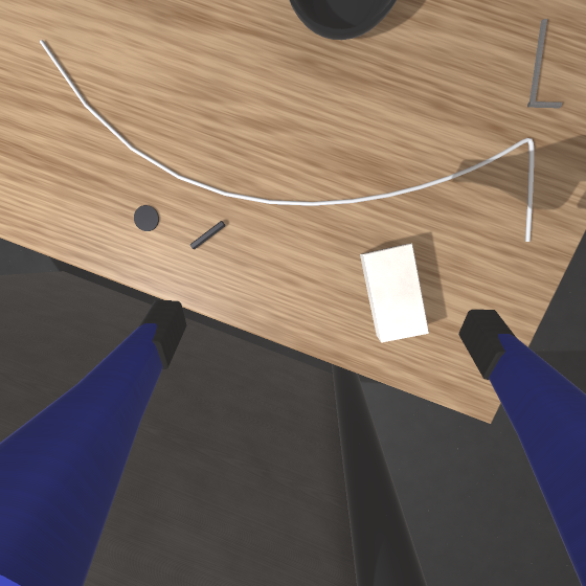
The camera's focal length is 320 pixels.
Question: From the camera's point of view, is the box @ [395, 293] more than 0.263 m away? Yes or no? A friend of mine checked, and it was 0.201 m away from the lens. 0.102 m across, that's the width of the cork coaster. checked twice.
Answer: no

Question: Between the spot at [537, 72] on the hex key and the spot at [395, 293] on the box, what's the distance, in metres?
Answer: approximately 0.159 m

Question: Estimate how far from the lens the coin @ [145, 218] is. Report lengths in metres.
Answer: approximately 0.226 m

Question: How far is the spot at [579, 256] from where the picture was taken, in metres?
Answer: approximately 0.824 m

